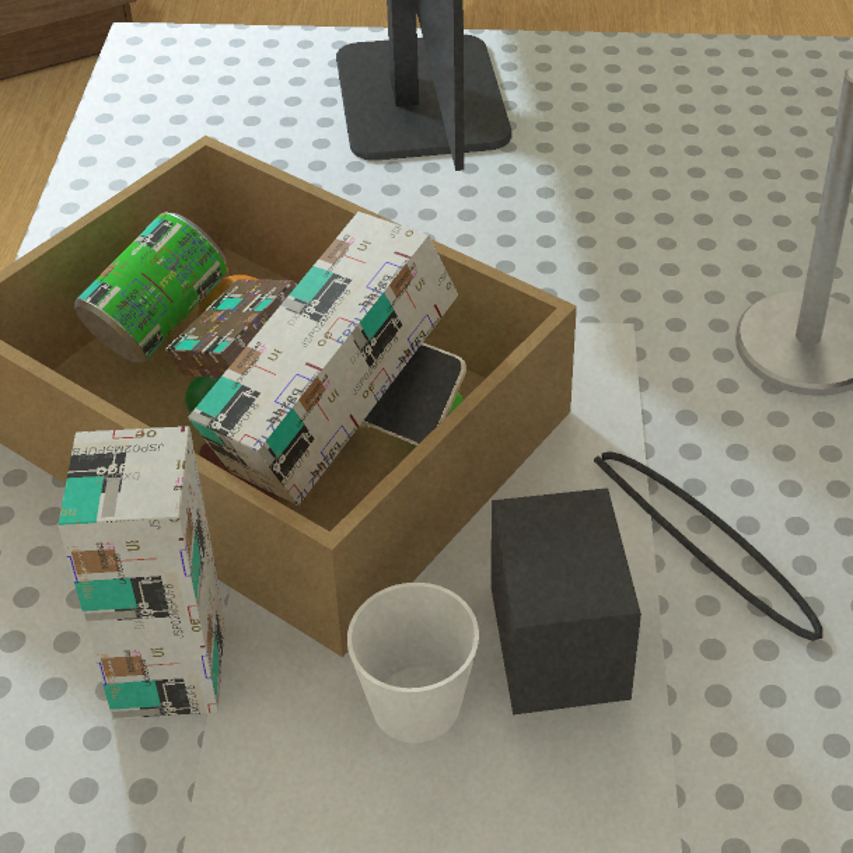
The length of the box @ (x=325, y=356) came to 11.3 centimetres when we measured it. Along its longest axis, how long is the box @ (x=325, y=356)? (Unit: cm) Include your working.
True size: about 11.3 cm (as stated)
There's nothing to calculate: the length is 11.3 cm.
